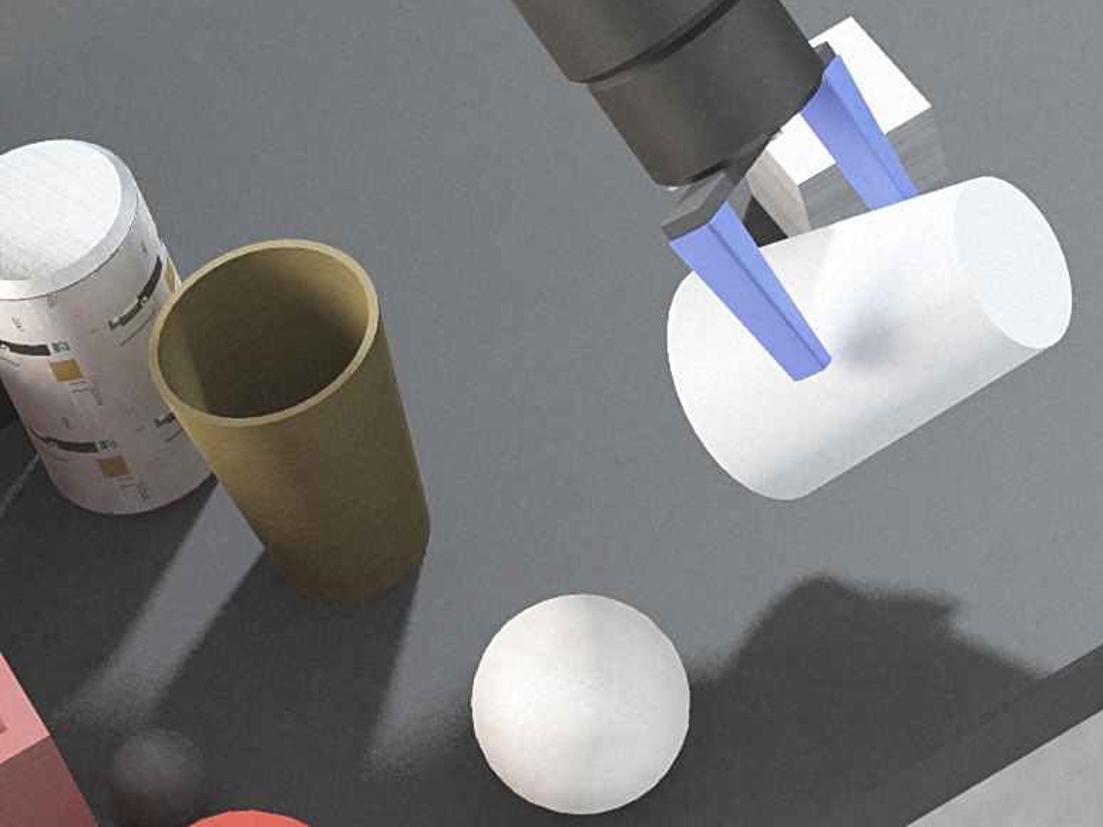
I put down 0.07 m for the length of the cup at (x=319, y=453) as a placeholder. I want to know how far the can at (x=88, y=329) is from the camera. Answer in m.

Depth: 1.66 m.

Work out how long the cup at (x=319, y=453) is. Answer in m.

It's 0.12 m long.

